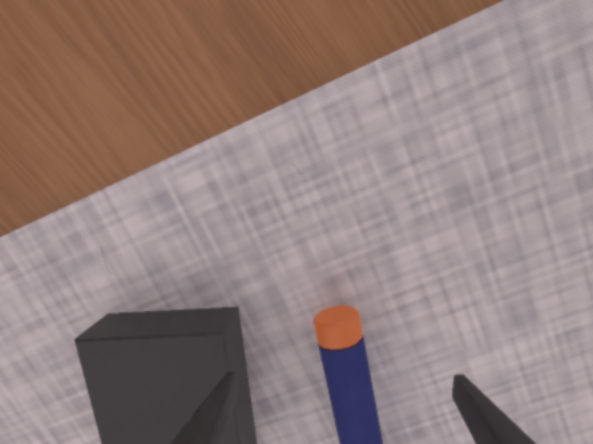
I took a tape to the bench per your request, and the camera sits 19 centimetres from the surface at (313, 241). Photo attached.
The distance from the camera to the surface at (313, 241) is 19 centimetres.
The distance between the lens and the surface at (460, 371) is 19.6 centimetres.
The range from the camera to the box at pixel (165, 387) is 17.9 centimetres.
